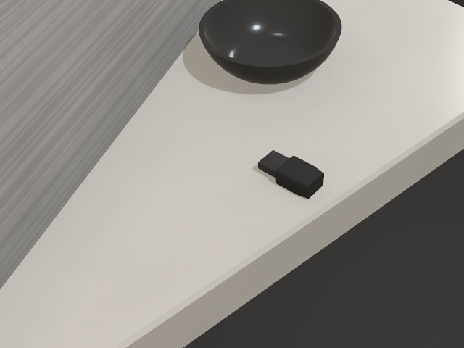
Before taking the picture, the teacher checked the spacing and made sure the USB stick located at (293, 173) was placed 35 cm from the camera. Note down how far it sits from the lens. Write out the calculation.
Depth = 35.0 cm (from the question)
No estimate is needed, so the answer is 35.0 cm.
